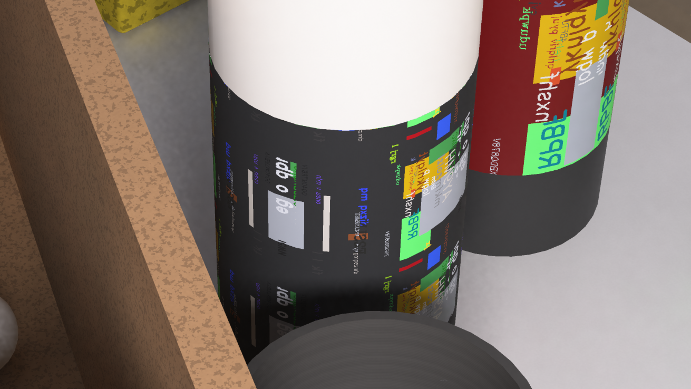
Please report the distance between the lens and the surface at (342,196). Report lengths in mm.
530
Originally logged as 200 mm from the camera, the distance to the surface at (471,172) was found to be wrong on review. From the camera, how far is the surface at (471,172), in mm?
665
